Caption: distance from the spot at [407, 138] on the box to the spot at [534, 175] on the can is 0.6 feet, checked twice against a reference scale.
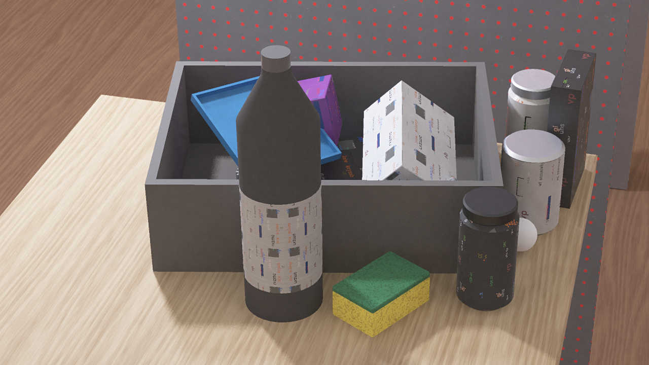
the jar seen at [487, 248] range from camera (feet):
5.8
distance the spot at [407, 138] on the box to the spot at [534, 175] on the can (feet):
0.6
